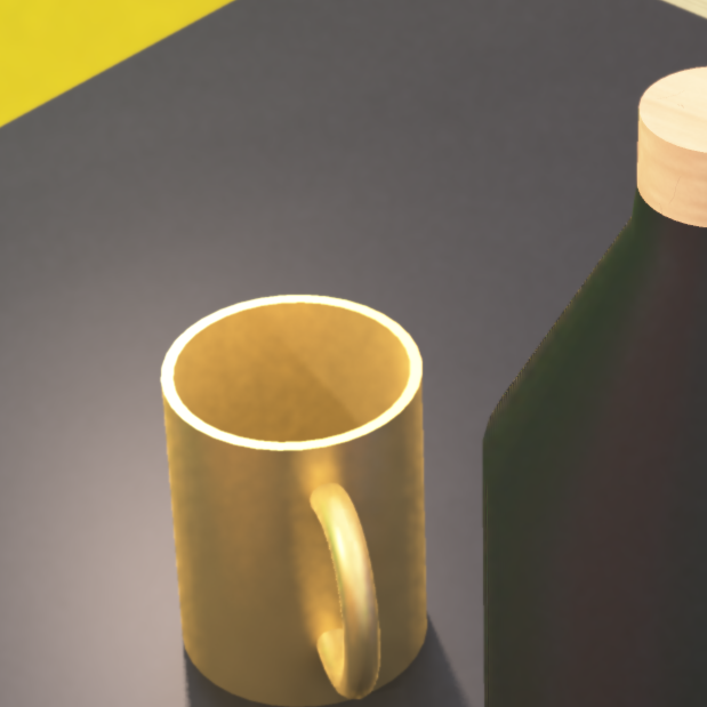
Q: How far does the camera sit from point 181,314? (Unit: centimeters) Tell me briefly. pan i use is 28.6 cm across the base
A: Somewhere near 107.8 cm.
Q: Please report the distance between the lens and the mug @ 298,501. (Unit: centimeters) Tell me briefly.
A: 87.5 cm from the camera.
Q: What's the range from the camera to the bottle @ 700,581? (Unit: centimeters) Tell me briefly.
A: That's 59.5 cm.
